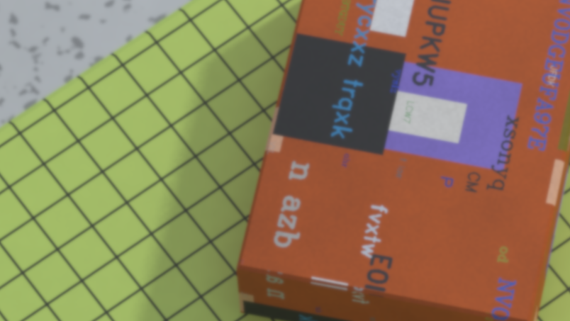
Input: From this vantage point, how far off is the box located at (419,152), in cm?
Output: Close to 96.7 centimetres.
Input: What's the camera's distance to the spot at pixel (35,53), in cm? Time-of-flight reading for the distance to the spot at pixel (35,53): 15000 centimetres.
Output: 15000 centimetres can't be right. It looks like about 176.9 centimetres.
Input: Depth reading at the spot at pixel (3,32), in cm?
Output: Maybe 177.3 centimetres.
